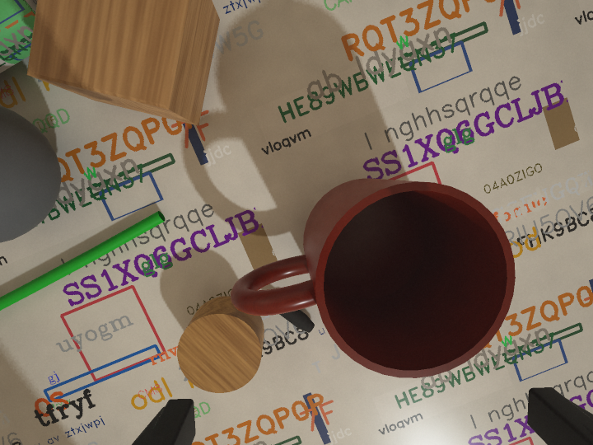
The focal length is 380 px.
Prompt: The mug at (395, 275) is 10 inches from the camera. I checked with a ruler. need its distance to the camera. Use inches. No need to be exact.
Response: 10 inches

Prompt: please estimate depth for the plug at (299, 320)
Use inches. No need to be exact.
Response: around 10 inches

